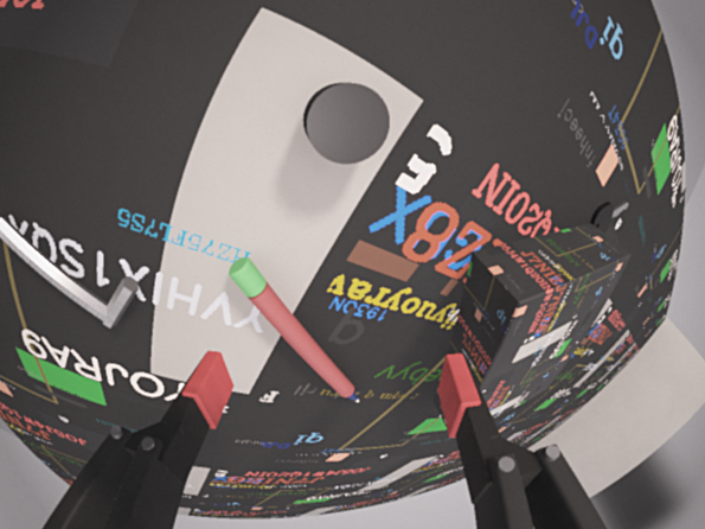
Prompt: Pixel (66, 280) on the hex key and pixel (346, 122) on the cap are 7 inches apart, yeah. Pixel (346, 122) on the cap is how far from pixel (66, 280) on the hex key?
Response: 7 inches

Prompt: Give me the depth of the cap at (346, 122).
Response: 4 inches

